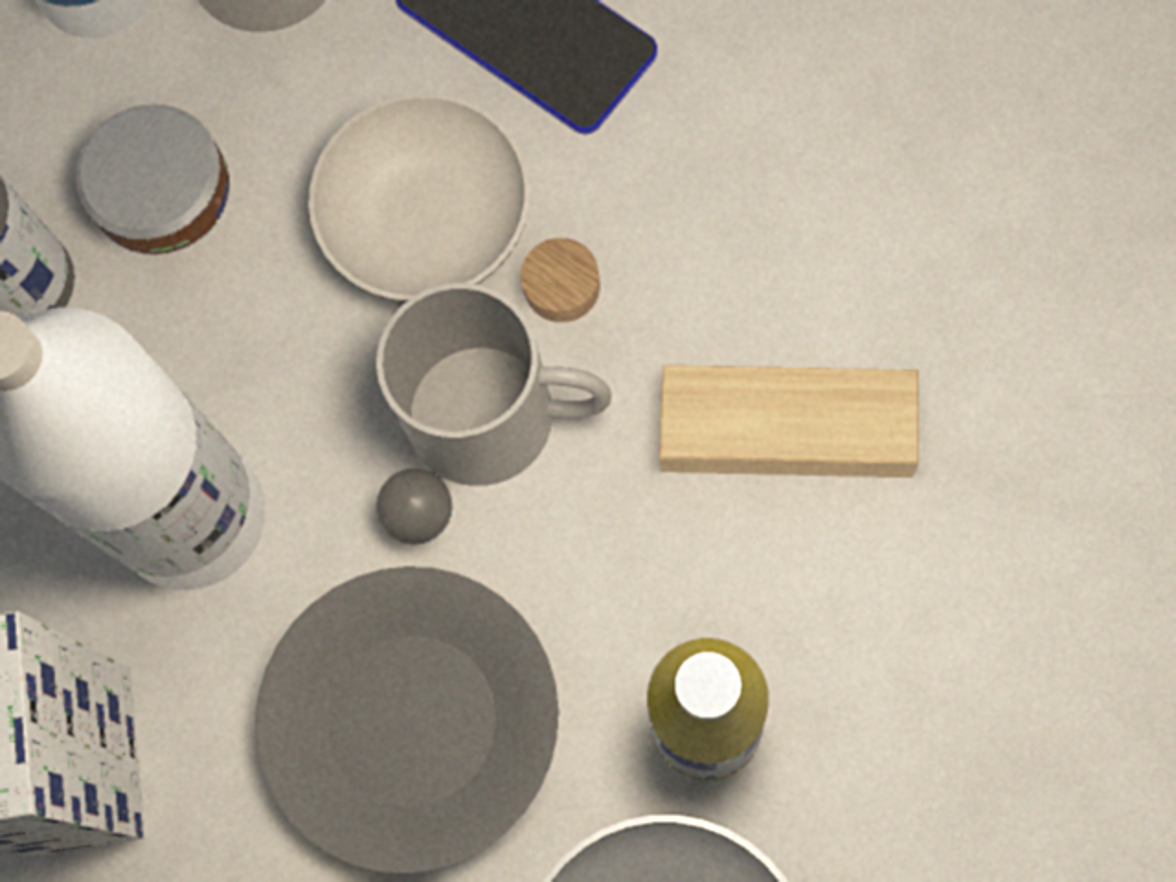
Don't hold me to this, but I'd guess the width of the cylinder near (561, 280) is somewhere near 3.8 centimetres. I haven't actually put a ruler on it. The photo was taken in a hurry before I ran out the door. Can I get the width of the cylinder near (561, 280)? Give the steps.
Depth ≈ 108.8 cm
Opposite edges: (522, 287), (598, 272)
Span in pixels = √((598 − 522)² + (287 − 272)²) = 77 px
Focal length ≈ 1890 px
Actual span = depth × span in pixels ÷ focal length = 108.8 × 77 ÷ 1890 = 4.4 cm
